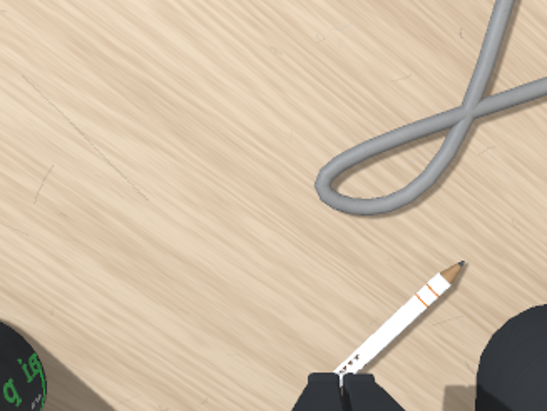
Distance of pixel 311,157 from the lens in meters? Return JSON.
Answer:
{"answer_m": 0.233}
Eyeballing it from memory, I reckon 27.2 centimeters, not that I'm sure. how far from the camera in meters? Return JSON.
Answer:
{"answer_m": 0.233}
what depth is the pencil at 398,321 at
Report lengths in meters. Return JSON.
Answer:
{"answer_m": 0.239}
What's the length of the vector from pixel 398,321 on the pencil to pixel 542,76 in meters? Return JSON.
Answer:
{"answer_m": 0.115}
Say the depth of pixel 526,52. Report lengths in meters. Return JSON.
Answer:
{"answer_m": 0.22}
